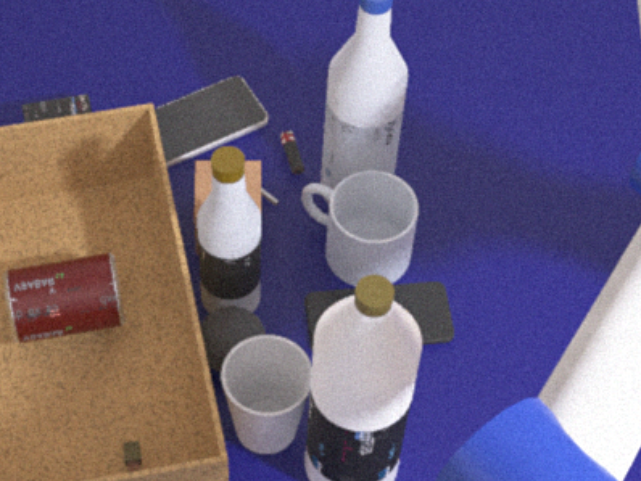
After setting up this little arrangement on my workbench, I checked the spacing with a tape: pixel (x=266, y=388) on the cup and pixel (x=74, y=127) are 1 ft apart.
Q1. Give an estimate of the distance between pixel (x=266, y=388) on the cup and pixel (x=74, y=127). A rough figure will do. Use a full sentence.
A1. A string stretched from pixel (x=266, y=388) on the cup to pixel (x=74, y=127) would measure 1 ft.

